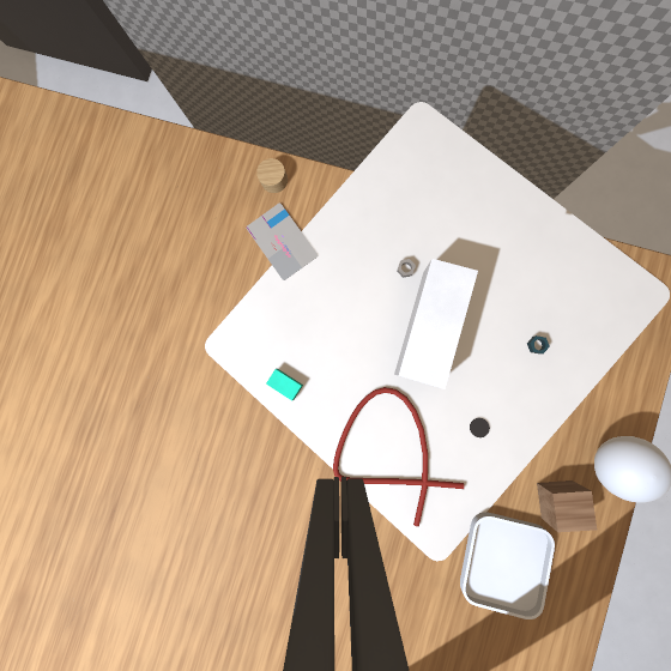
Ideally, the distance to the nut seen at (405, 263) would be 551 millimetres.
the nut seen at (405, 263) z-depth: 480 millimetres
